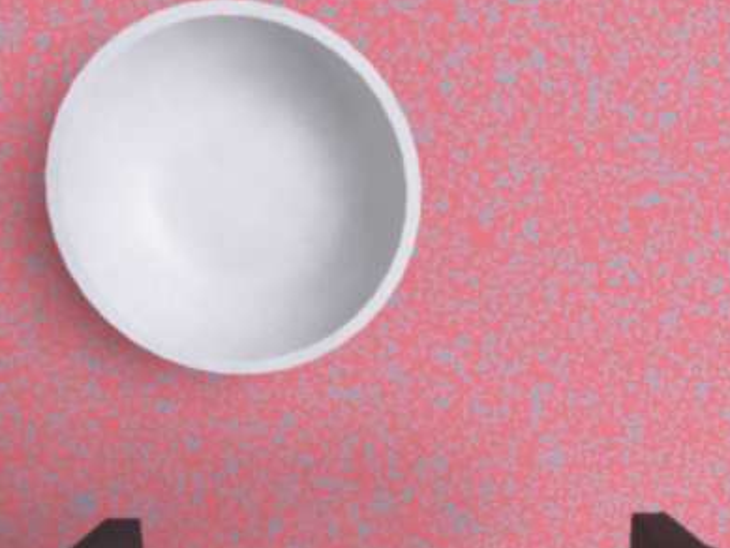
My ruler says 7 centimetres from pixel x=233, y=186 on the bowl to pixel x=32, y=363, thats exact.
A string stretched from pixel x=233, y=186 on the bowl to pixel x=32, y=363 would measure 7 centimetres.
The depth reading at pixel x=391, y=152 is 13.6 centimetres.
